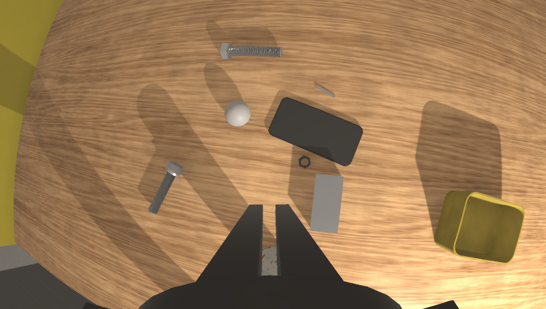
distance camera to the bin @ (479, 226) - 14.2 inches
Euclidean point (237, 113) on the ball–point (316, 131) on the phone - 5.4 inches
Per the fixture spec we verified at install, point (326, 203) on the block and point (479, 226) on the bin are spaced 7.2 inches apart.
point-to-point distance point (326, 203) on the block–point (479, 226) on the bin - 7.2 inches
